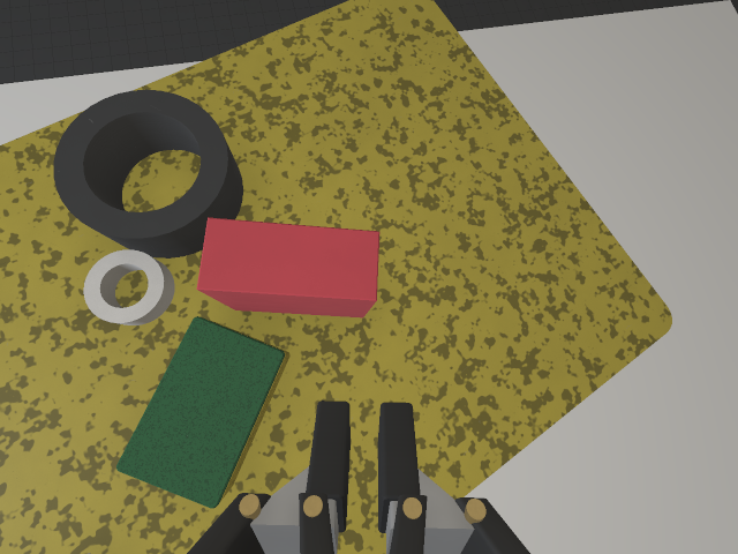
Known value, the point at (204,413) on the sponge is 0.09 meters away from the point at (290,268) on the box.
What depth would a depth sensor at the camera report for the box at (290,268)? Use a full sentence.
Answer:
In camera coordinates, the box at (290,268) has a depth of 0.17 meters.
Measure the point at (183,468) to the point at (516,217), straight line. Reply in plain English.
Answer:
Straight-line distance, the point at (183,468) to the point at (516,217): 0.258 meters.
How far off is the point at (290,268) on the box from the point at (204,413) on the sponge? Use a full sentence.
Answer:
A string stretched from the point at (204,413) on the sponge to the point at (290,268) on the box would measure 0.09 meters.
